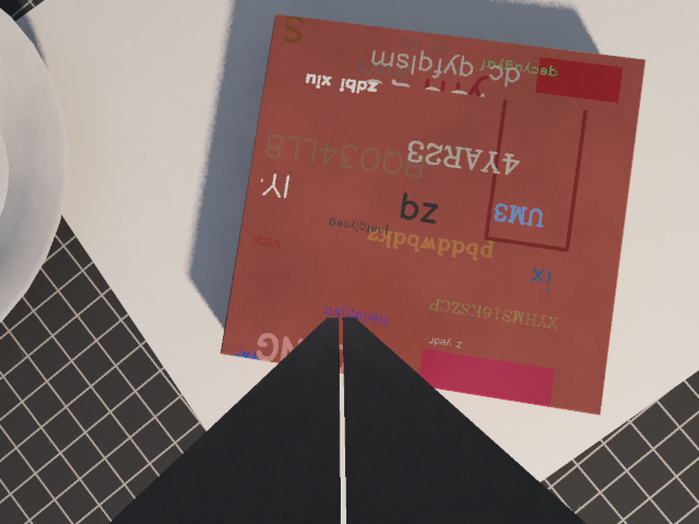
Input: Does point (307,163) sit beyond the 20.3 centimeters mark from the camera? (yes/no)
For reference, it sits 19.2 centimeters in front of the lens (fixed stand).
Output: no
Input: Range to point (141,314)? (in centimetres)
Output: Depth: 21.5 centimeters.
